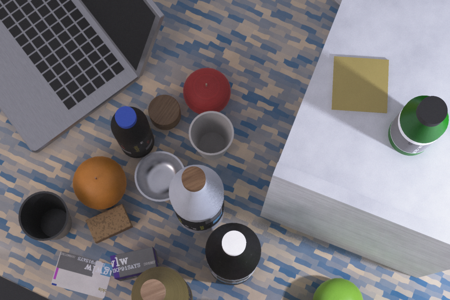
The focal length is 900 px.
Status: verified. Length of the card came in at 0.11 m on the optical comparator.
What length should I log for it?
It's 0.11 m long.
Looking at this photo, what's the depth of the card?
The camera is 1.796 m from the card.
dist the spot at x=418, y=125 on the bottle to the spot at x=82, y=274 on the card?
It comes to 0.848 m.
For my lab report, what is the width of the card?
0.069 m
